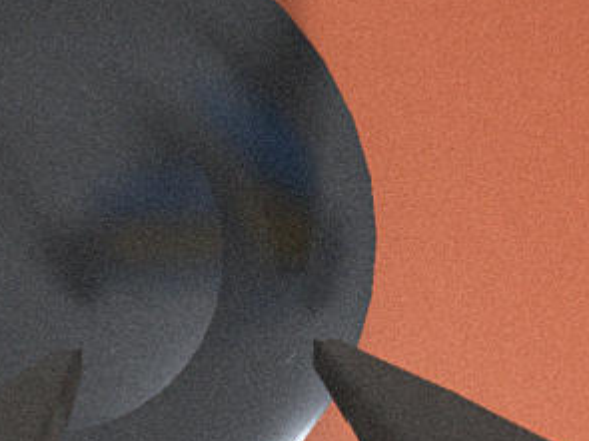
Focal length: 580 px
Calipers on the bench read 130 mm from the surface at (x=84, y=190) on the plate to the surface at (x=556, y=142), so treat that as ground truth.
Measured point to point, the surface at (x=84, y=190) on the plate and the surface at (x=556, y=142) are 130 mm apart.
